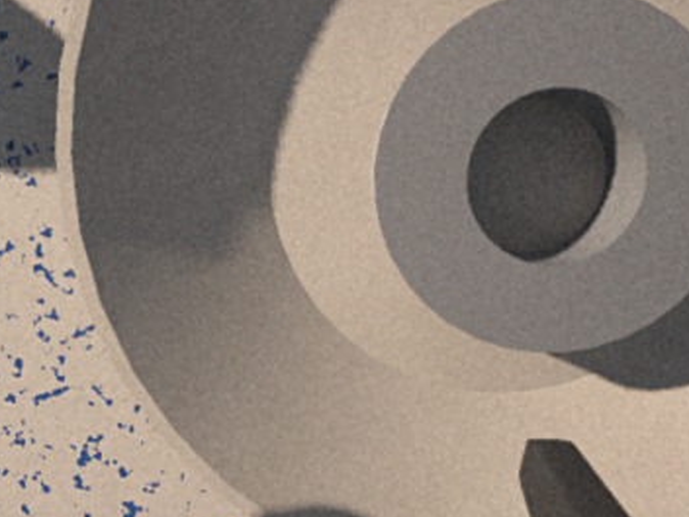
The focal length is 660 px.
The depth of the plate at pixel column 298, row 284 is 14.4 cm.
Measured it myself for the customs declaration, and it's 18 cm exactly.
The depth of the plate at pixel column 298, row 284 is 18 cm.
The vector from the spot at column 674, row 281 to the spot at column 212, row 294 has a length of 11.1 cm.
